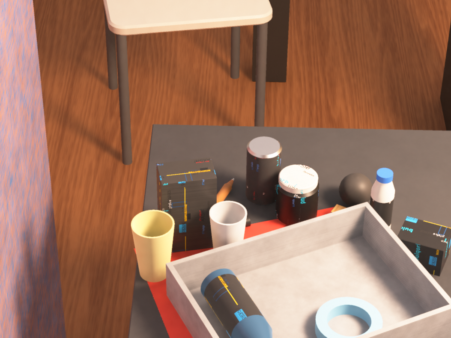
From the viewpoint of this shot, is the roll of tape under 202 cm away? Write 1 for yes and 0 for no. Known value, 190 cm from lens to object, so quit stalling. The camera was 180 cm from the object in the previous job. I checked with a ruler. 1
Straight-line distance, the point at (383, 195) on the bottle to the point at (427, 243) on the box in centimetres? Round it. 11 cm
